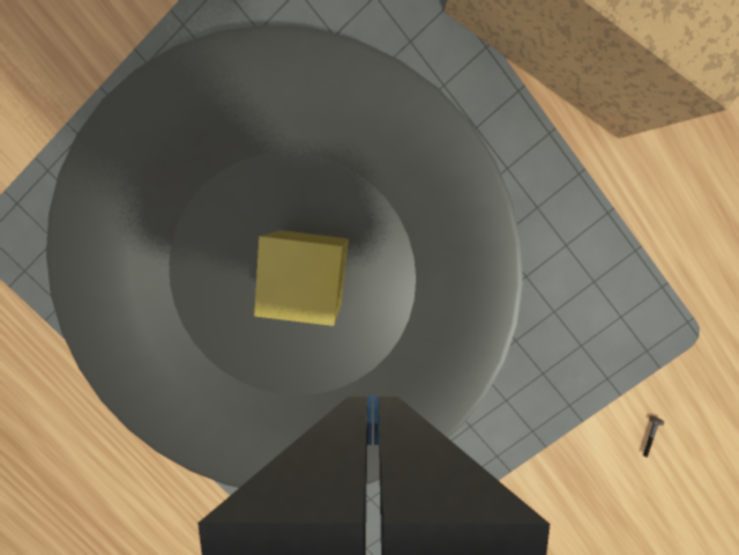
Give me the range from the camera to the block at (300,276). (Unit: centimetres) 16.7 cm.
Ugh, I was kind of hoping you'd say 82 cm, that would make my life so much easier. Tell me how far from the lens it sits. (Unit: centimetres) 16.7 cm.
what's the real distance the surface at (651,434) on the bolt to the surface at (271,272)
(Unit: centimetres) 23.8 cm.
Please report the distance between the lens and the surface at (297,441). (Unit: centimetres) 8.7 cm.
